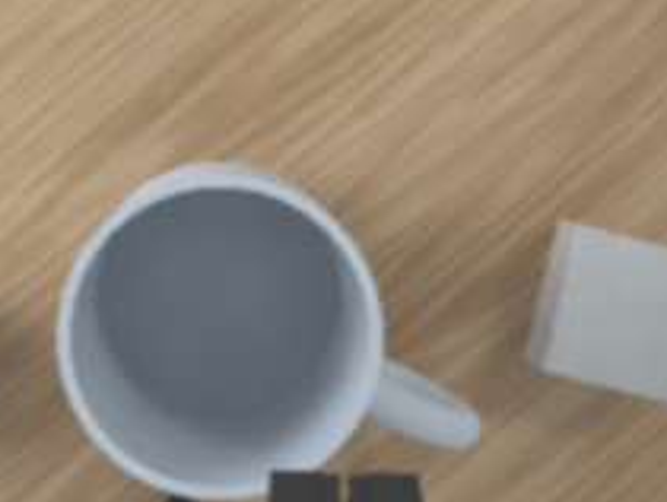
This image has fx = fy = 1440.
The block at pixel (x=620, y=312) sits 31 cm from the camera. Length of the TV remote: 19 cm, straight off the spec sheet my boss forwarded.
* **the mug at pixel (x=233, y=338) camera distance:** 32 cm
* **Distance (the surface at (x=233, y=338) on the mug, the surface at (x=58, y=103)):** 6 cm
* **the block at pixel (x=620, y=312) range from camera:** 31 cm
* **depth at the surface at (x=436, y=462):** 33 cm
